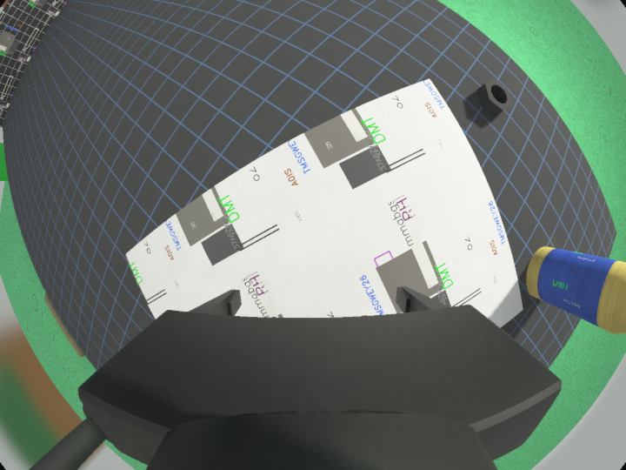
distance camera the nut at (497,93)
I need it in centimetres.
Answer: Maybe 13.2 centimeters.
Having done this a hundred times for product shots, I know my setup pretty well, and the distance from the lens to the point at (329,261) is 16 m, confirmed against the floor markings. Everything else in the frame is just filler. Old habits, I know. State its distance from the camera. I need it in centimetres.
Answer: I think there's been a mix-up: it looks like 15.9 centimeters, not 16 m.
